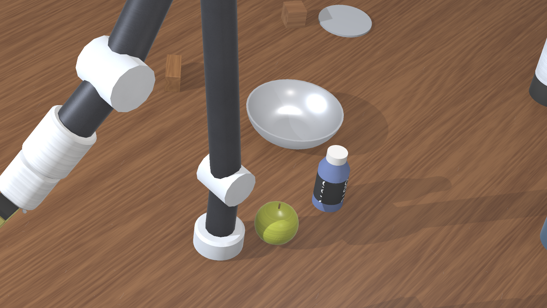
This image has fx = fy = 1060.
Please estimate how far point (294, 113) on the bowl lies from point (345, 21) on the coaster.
11.8 inches
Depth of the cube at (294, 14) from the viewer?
74.4 inches
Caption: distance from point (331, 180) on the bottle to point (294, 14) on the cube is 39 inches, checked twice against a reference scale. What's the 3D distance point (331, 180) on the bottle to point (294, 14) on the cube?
39 inches
